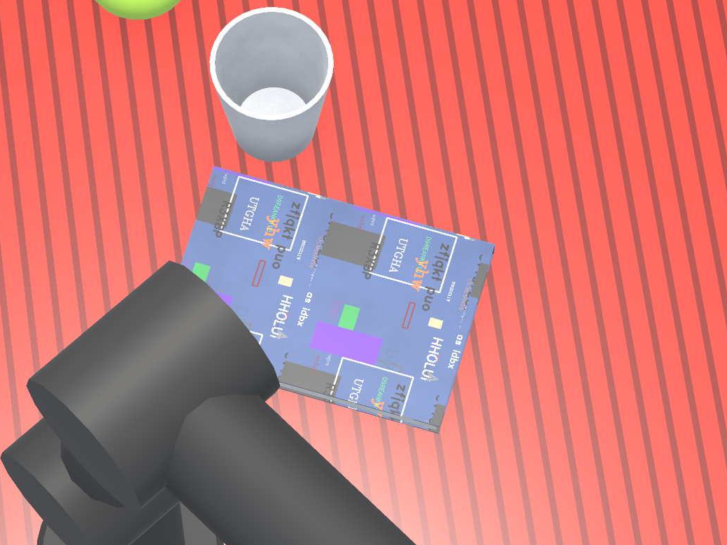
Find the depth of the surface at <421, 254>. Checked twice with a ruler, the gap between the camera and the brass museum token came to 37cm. 223cm
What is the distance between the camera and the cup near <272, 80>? 227cm
